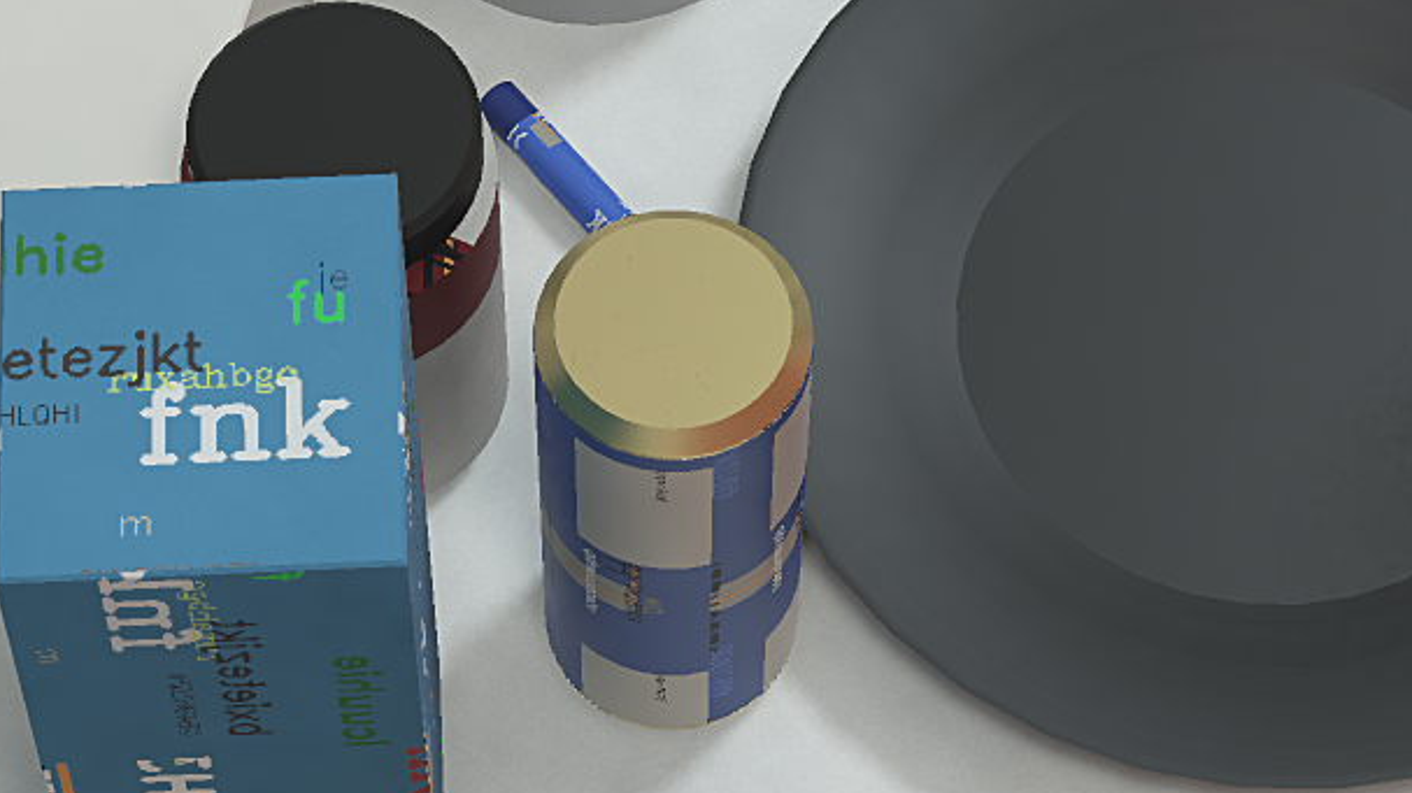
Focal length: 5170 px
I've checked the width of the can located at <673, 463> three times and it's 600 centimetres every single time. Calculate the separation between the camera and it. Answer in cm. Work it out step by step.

600 centimetres can't be right, so I'll go by the picture.
Real size ≈ 5.1 cm
Endpoints: (540, 469), (806, 469)
Size in pixels = 806 - 540 = 266 px
Depth = focal length × real size / size in pixels = 5170 × 5.1 / 266 = 99.1 cm
